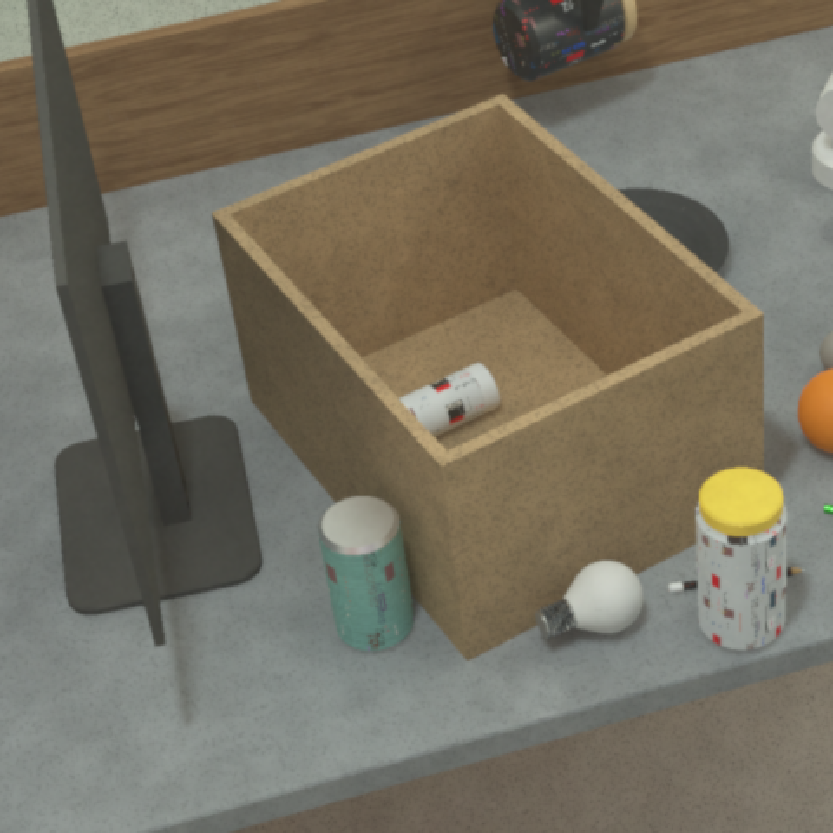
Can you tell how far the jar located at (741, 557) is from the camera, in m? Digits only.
1.66

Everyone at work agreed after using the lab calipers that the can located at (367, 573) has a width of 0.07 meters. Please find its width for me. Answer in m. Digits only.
0.07

